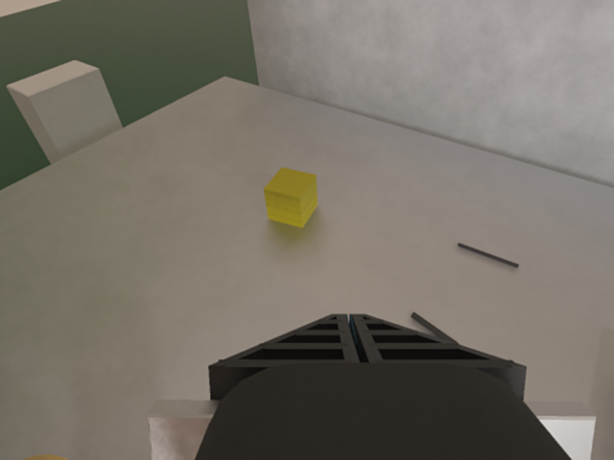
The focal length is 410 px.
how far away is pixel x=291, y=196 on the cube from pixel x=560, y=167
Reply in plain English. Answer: As the crow flies, pixel x=291, y=196 on the cube to pixel x=560, y=167 is 0.43 m.
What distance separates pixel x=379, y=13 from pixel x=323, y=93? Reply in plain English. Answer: The vector from pixel x=379, y=13 to pixel x=323, y=93 has a length of 0.19 m.
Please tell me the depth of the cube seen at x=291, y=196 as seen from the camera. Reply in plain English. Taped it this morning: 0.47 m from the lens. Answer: The cube seen at x=291, y=196 is at a depth of 0.47 m.
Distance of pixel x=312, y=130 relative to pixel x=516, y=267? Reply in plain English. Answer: The straight-line distance between pixel x=516, y=267 and pixel x=312, y=130 is 0.37 m.
